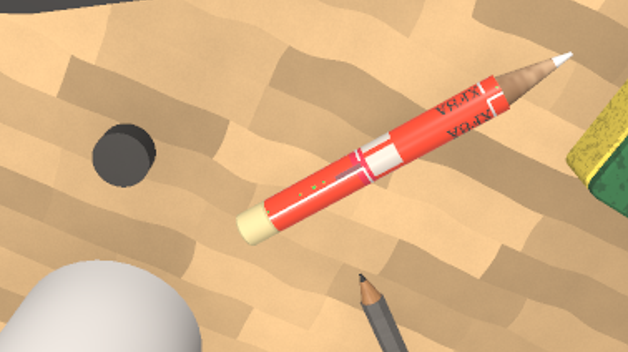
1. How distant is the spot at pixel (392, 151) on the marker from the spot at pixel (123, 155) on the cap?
About 9.4 cm.
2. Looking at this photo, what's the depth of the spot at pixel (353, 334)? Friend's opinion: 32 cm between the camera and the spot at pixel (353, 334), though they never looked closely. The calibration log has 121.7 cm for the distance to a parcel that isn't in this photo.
Depth: 30.3 cm.
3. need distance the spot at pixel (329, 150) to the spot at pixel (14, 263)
About 13.4 cm apart.
